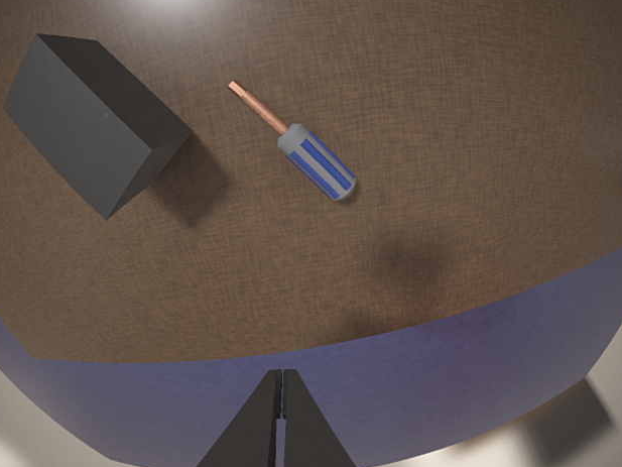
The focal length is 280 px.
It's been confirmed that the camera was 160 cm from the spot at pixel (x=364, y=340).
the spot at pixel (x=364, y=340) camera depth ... 160 cm.
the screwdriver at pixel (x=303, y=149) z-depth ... 15 cm.
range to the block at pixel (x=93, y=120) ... 10 cm.
